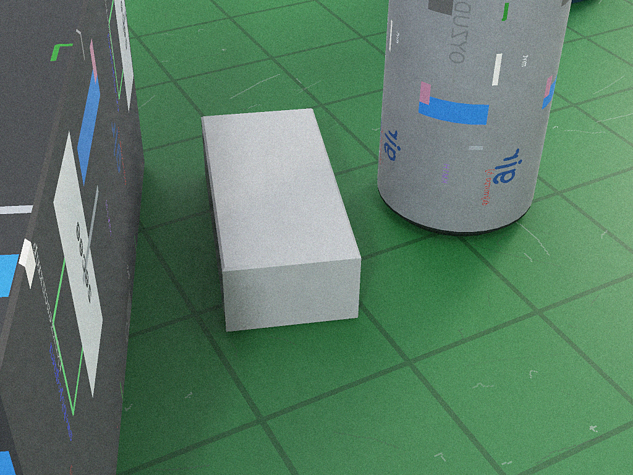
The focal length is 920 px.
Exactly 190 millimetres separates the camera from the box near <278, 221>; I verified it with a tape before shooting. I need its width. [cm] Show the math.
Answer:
Distance from the camera = 19.0 cm (given)
Edge pixels: (212, 226), (344, 208)
Size in the image = sqrt((344 - 212)^2 + (226 - 208)^2) = 133 px
True size = distance from the camera * size in the image / focal length = 19.0 * 133 / 920 = 2.7 cm
